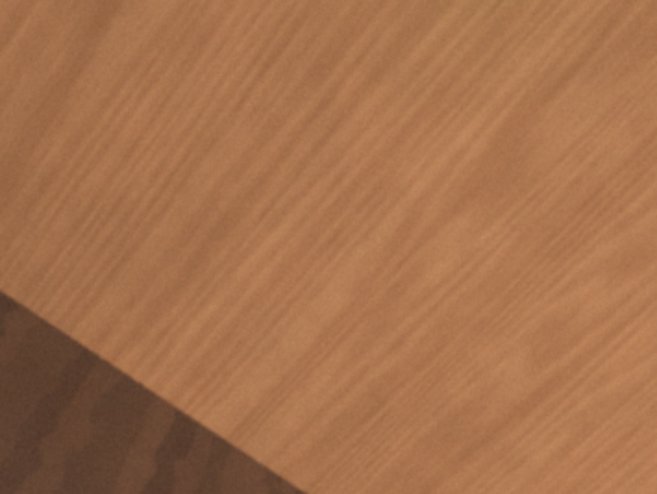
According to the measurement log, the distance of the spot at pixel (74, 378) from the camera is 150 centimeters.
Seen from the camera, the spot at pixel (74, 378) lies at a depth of 150 centimeters.
